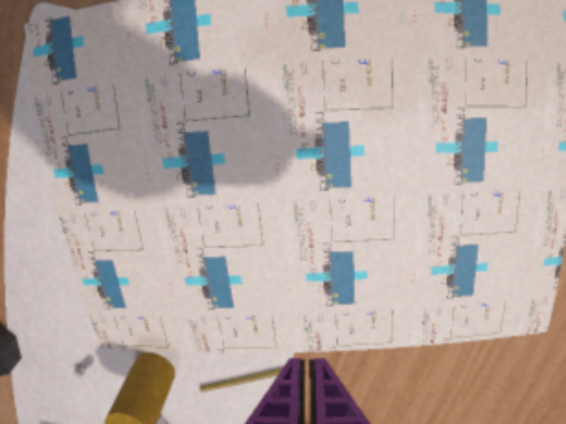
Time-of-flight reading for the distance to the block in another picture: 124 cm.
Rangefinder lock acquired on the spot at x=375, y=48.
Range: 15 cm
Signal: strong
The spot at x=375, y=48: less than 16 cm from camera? Yes.
